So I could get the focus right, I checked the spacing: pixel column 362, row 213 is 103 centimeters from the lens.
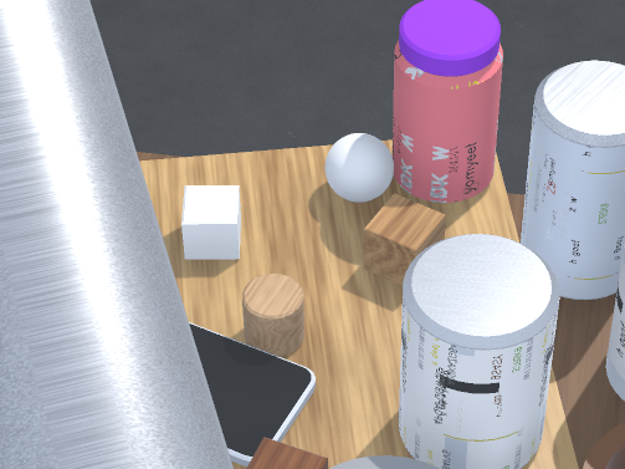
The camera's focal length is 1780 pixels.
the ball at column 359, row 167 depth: 101 centimeters.
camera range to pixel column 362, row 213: 103 centimeters.
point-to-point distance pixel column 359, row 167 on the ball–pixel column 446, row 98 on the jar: 7 centimeters.
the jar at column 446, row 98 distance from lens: 97 centimeters.
